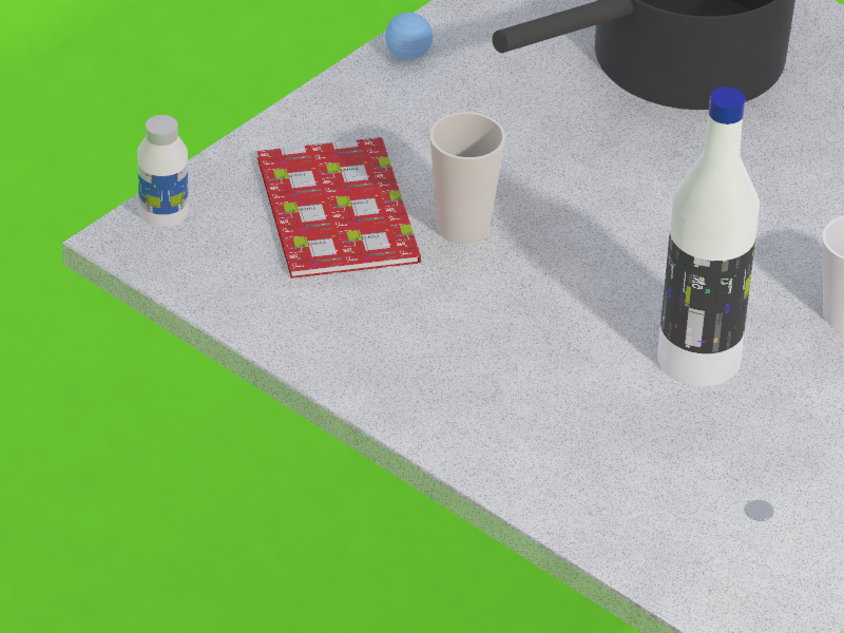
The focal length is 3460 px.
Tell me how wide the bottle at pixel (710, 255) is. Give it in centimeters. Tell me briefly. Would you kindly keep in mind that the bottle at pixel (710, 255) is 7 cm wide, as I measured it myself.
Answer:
7 cm
